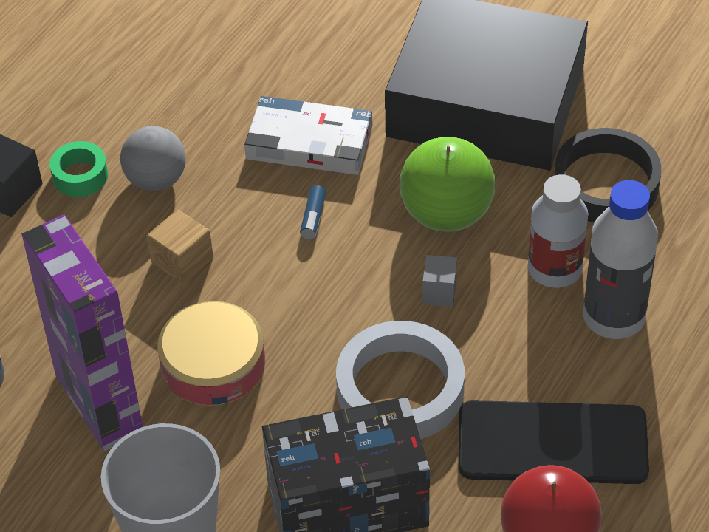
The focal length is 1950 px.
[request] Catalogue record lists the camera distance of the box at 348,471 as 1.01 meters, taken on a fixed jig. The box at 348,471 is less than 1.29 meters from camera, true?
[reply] yes
